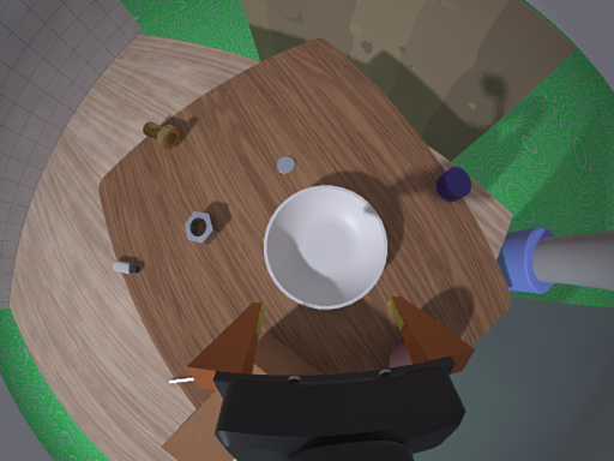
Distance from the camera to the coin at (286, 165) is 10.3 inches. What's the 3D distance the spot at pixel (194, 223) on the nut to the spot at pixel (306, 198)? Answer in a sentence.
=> I get 5 inches.
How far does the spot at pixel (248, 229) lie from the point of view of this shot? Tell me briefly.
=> Depth: 10.1 inches.
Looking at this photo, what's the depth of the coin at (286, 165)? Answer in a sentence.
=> The answer is 10.3 inches.
